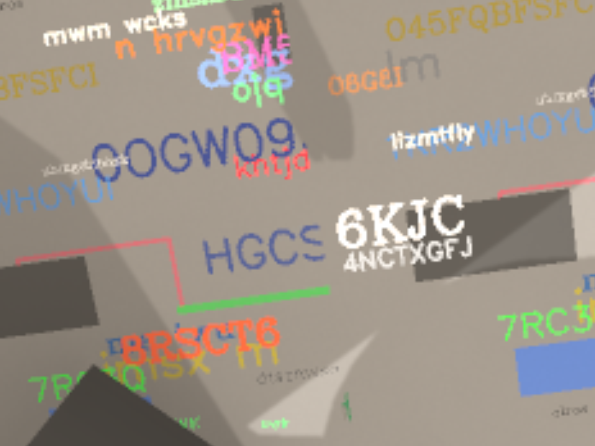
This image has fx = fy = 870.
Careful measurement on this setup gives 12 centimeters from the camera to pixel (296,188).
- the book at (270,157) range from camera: 12 centimeters
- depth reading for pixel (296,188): 12 centimeters
